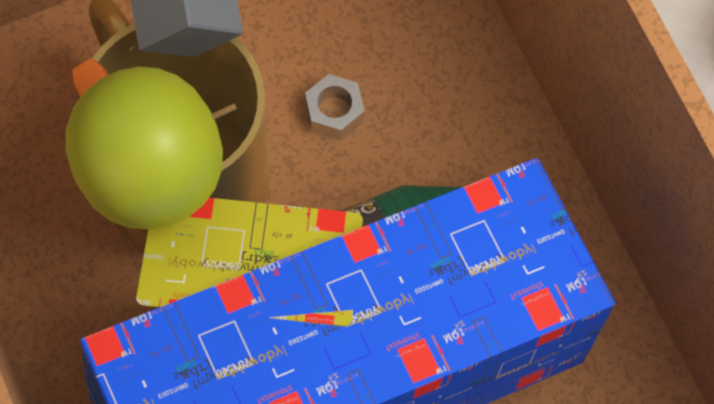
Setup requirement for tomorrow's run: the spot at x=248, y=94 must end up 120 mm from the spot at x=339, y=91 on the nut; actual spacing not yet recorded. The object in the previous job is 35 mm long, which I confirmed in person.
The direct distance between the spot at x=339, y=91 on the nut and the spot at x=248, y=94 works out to 70 mm.
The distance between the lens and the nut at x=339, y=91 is 951 mm.
